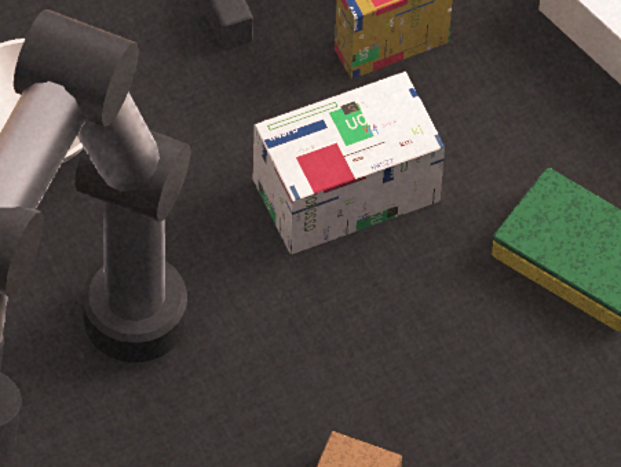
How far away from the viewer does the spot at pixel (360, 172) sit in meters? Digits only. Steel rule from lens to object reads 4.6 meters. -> 4.6
